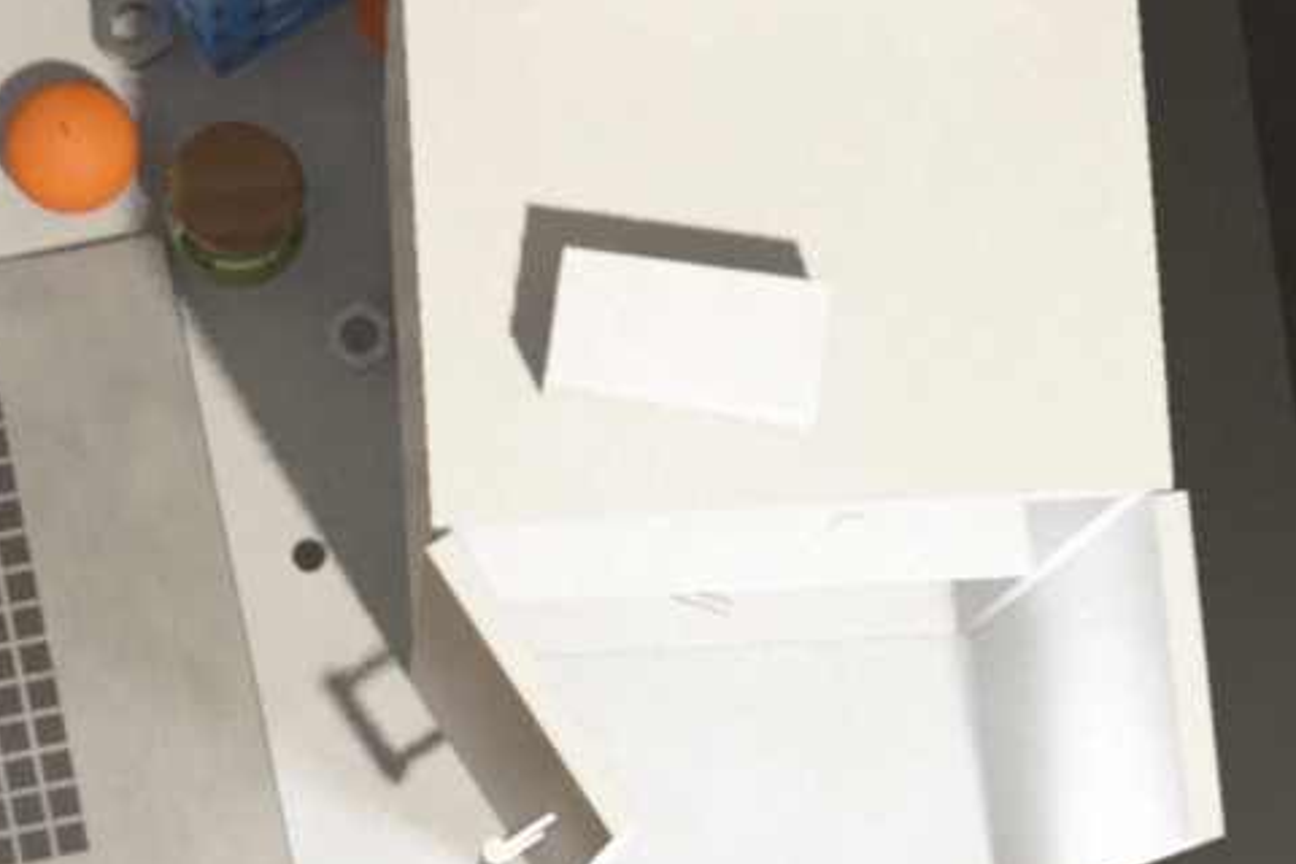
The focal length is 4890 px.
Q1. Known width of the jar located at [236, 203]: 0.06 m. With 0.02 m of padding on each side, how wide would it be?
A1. 0.1 m

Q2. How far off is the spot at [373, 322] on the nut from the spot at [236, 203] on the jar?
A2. 0.1 m

